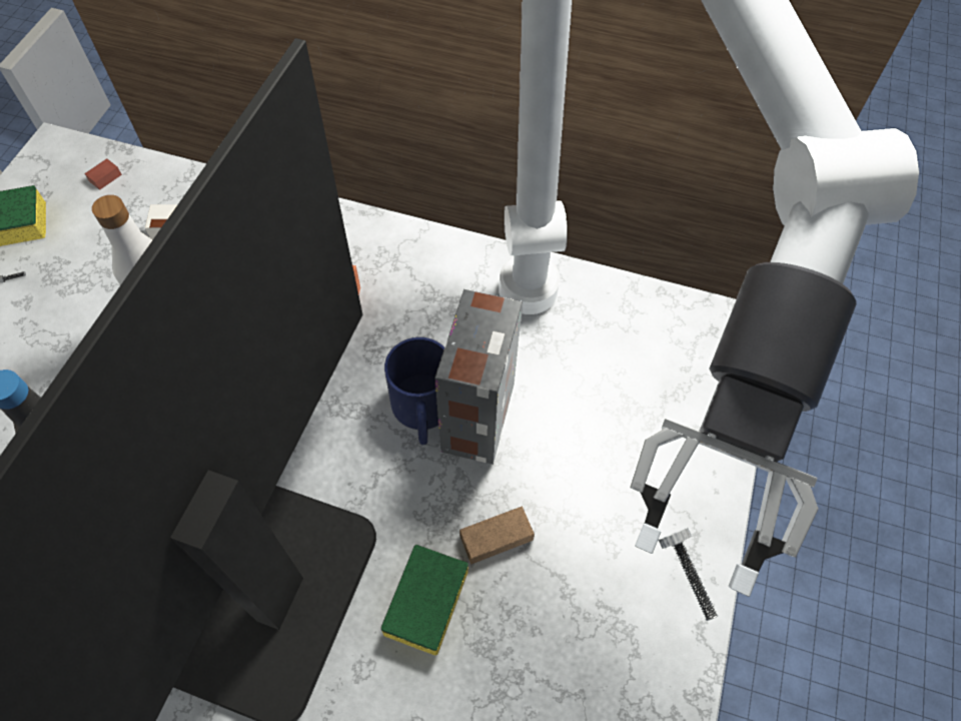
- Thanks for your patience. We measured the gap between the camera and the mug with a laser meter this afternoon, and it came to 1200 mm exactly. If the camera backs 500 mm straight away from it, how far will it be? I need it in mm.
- 1700 mm
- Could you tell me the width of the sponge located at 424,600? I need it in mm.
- 77 mm
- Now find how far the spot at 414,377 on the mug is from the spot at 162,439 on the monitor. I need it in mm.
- 565 mm
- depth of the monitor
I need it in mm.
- 660 mm
